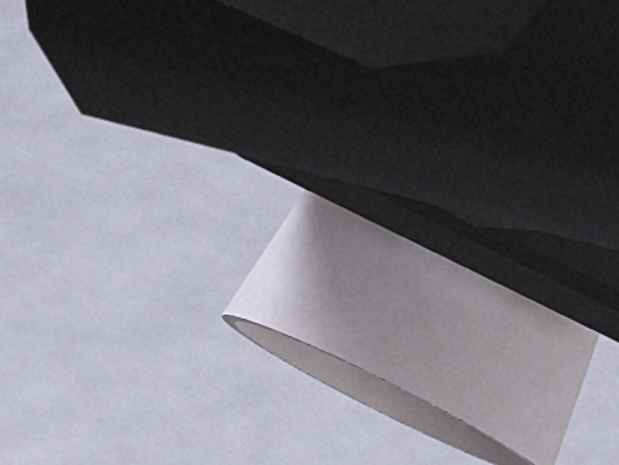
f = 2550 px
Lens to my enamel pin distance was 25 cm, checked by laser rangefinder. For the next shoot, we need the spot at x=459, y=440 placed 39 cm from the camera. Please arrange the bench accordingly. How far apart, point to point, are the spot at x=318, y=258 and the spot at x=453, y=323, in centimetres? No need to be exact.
3 cm
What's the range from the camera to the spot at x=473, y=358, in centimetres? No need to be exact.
48 cm from the camera.
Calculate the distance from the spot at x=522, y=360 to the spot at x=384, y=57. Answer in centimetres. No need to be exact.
That's roughly 23 cm.
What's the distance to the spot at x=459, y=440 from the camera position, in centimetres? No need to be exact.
Roughly 53 cm from the viewpoint.
